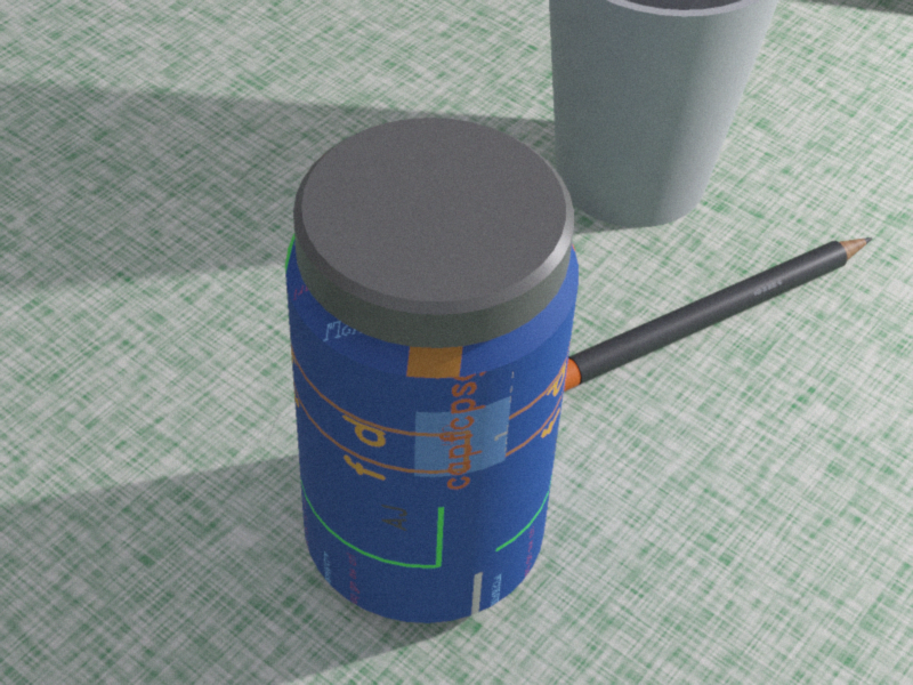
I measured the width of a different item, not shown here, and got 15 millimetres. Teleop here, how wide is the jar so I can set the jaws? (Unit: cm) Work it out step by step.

Depth ≈ 36.9 cm
Endpoints: (292, 370), (566, 370)
Span in the image = 566 − 292 = 274 px
Focal length ≈ 1520 px
Physical span = depth × span in the image ÷ focal length = 36.9 × 274 ÷ 1520 = 6.7 cm
